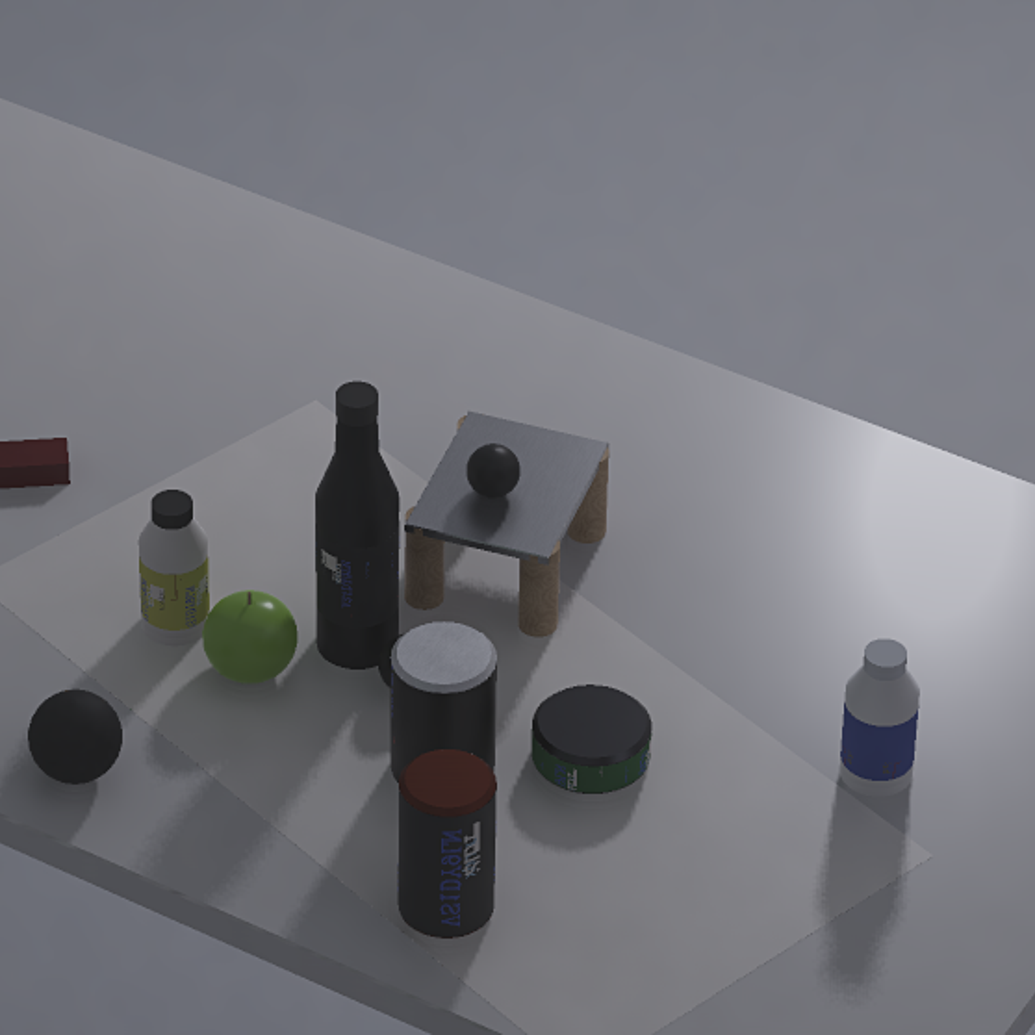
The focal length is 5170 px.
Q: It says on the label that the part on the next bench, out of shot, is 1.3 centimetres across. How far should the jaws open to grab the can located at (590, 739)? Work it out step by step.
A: Distance from the camera ≈ 364.7 cm
Opposite edges: (534, 735), (650, 742)
Size in pixels = √((650 - 534)² + (742 - 735)²) = 116 px
Real size = distance from the camera × size in pixels / focal length = 364.7 × 116 / 5170 = 8.2 cm
